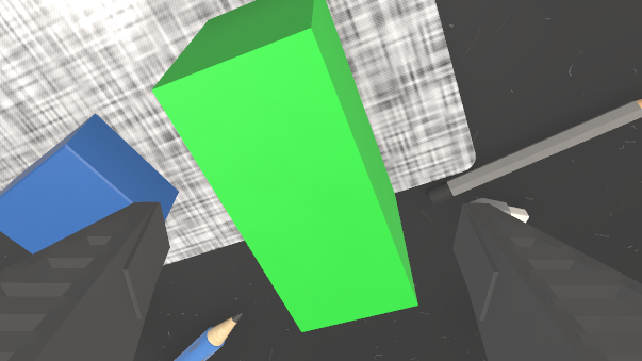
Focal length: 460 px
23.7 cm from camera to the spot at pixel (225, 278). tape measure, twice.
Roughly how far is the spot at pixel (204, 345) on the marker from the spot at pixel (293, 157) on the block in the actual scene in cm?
17.3 cm
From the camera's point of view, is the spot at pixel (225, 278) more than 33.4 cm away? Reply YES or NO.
NO.
